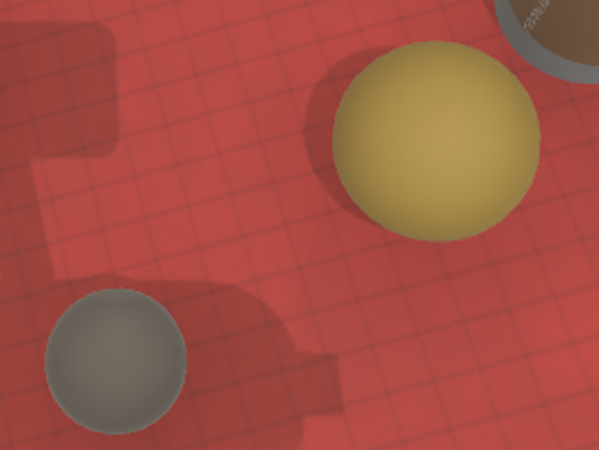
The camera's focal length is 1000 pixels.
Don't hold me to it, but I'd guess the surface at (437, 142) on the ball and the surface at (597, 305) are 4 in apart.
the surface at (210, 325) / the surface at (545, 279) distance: 3.9 in.
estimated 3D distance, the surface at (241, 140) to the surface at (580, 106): 4.2 in.
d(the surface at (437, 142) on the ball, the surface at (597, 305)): 3.3 in.
